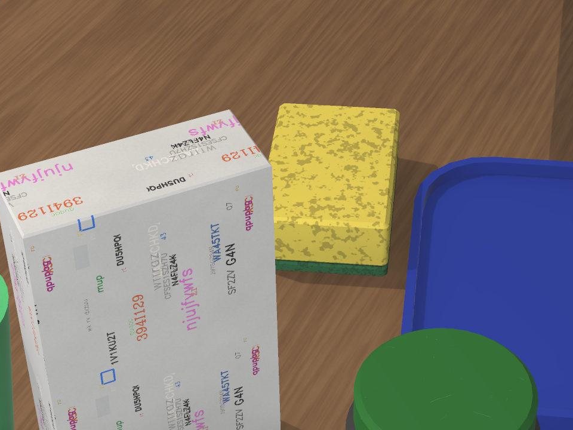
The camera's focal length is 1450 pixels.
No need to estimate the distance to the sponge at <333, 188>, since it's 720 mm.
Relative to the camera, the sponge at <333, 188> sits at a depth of 720 mm.
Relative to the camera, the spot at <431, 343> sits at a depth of 484 mm.
